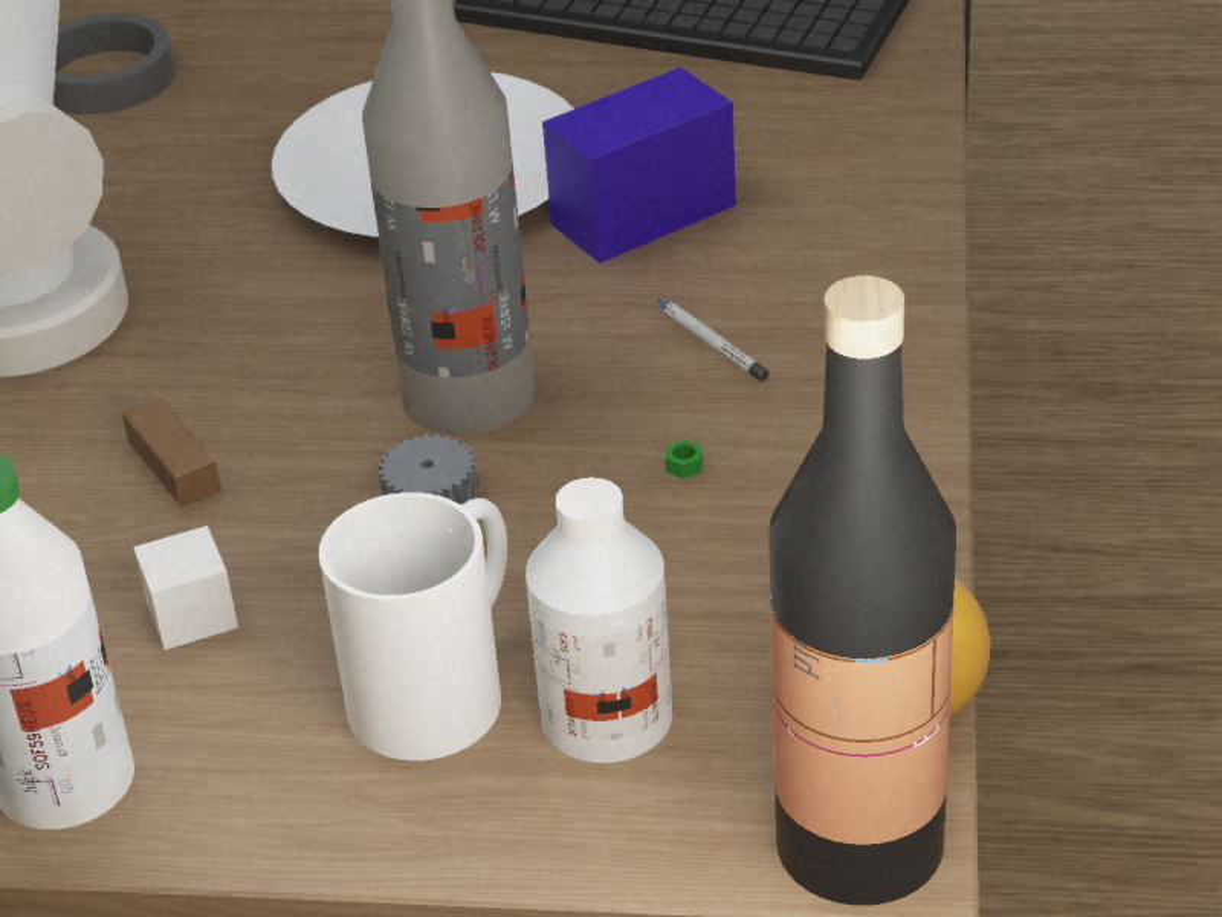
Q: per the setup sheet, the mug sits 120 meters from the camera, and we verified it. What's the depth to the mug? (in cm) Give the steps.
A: 120 meters can't be right, so I'll go by the picture.
Actual span ~ 12.7 cm
Opposite edges: (413, 492), (413, 760)
Span in pixels = 760 - 492 = 268 px
Focal length ~ 2460 px
Distance from the camera = focal length * actual span / span in pixels = 2460 * 12.7 / 268 = 116.6 cm
